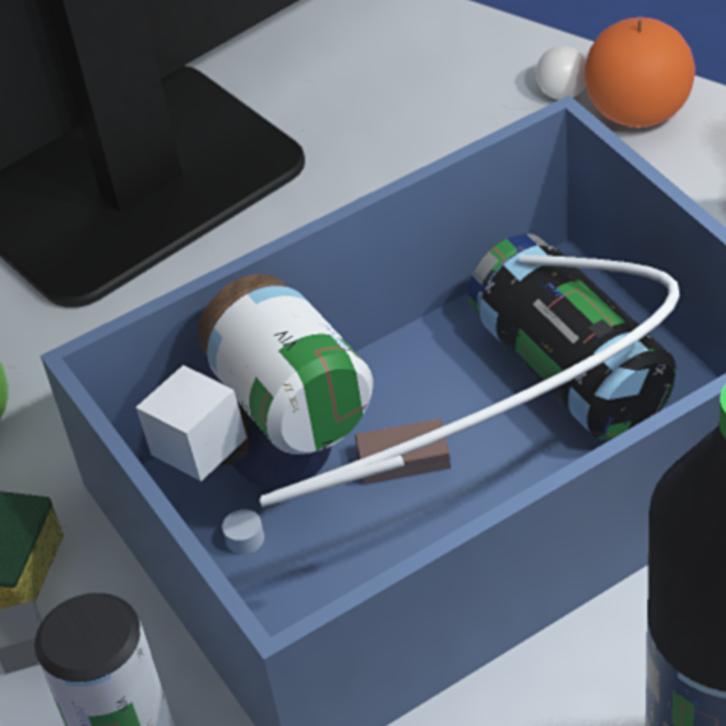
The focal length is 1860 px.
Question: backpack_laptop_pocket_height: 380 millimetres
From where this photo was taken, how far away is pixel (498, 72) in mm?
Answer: Roughly 1420 millimetres.

